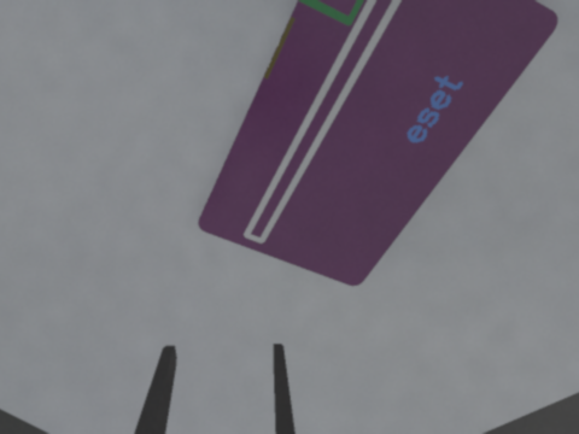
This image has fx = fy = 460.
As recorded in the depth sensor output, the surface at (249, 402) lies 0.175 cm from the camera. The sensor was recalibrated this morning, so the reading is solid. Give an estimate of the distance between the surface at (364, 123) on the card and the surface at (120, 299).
Approximately 0.094 m

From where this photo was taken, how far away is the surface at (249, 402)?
0.175 cm can't be right. It looks like about 0.175 m.

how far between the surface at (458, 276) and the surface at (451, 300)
Approximately 0.01 m

